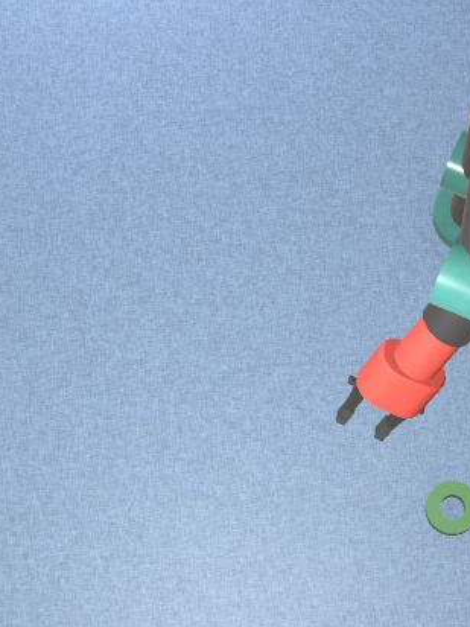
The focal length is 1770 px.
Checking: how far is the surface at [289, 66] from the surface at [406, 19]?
~0.18 m
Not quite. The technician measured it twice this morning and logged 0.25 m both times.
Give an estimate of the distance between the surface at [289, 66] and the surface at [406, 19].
0.25 m
